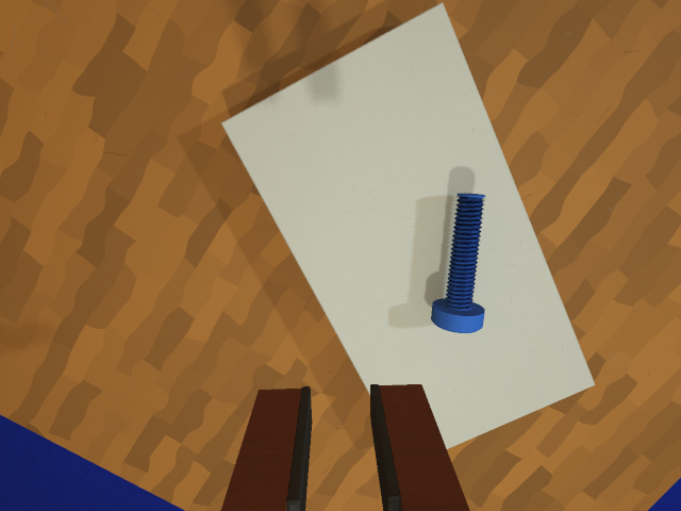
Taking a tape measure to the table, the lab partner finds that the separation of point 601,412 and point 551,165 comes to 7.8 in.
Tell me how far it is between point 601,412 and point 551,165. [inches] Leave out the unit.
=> 7.8
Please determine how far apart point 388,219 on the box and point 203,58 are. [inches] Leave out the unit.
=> 6.1
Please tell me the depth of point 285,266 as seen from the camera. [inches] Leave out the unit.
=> 11.3
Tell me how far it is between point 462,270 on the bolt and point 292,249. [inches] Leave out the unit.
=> 4
